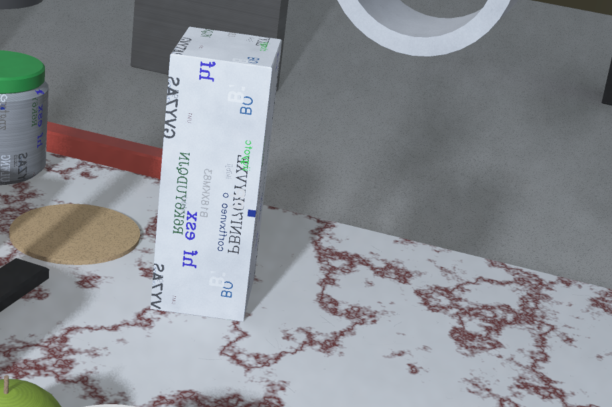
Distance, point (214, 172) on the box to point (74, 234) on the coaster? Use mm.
189 millimeters

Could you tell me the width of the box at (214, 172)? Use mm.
73 millimeters

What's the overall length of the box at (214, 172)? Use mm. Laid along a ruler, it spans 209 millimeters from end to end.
209 millimeters

